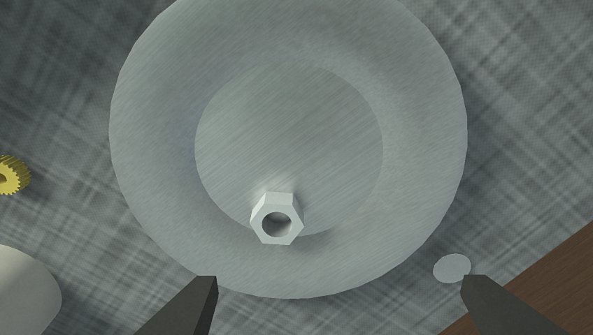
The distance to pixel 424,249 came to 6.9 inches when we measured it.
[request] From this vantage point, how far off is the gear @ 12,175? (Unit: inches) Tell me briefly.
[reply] Depth: 5.9 inches.
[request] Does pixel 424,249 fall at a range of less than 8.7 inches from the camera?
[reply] yes
